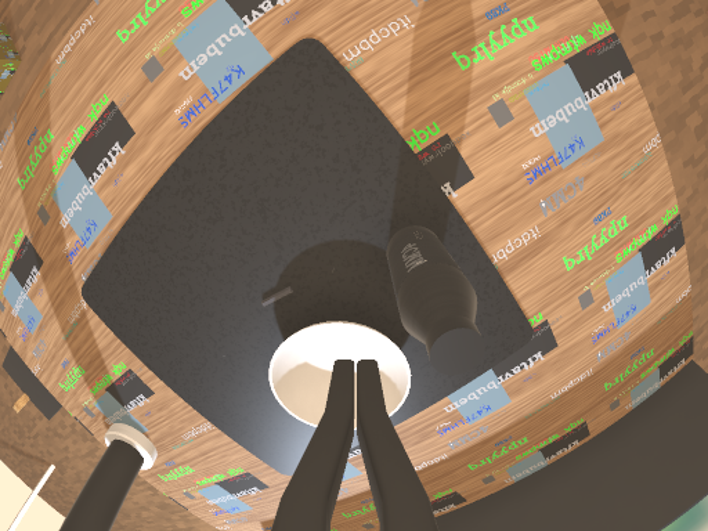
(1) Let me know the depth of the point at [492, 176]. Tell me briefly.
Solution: 29.5 cm or so.
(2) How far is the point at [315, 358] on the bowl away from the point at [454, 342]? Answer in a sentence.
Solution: The distance is about 21.6 cm.
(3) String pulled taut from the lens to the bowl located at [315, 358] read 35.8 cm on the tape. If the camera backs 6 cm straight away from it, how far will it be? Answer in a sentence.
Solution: That would be 41.8 cm.
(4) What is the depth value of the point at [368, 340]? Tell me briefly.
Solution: 34.6 cm from the camera.
